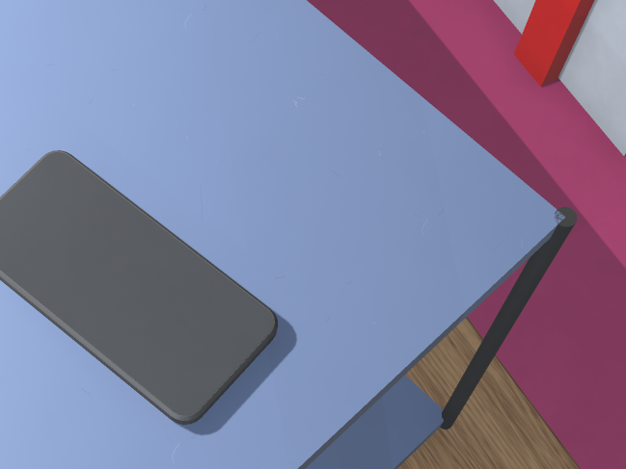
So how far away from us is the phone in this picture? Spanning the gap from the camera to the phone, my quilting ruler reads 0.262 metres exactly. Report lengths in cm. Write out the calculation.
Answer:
Depth ~ 26.2 cm, as given
So the depth is 26.2 cm.
